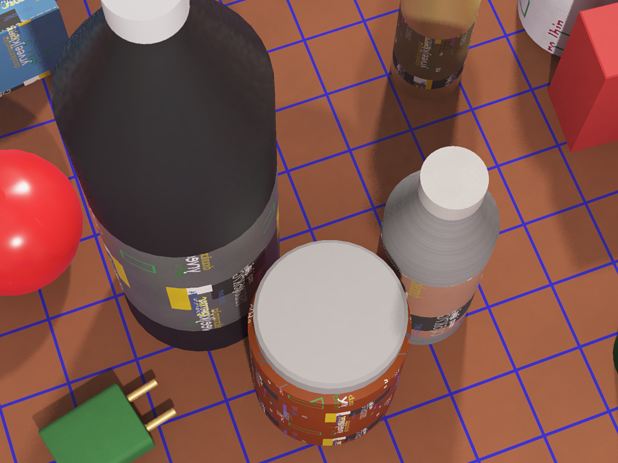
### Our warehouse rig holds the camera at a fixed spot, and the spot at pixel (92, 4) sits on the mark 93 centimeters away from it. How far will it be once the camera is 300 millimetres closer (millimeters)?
That would be 630 millimetres.

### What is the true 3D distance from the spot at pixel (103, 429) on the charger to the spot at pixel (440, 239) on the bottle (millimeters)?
251 millimetres

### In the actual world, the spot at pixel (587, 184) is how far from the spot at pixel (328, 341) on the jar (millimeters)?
I get 274 millimetres.

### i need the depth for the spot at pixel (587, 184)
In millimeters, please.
It's 886 millimetres away.

